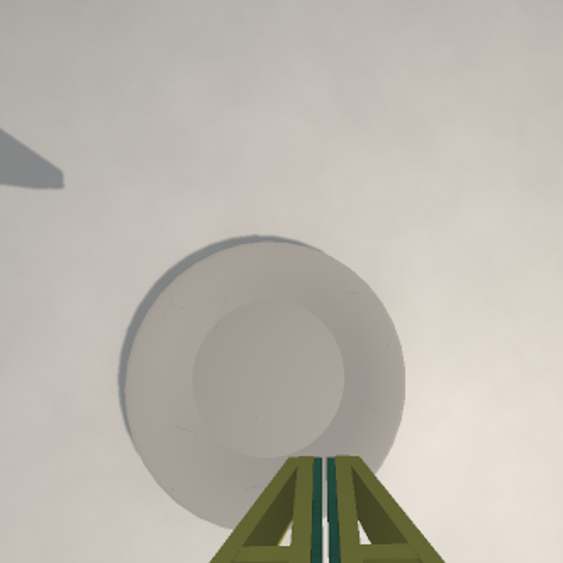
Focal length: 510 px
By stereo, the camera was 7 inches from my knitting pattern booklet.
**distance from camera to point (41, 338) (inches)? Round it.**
about 15 inches

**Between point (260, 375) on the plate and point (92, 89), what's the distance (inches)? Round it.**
about 10 inches

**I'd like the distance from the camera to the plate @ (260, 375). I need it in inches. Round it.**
about 15 inches

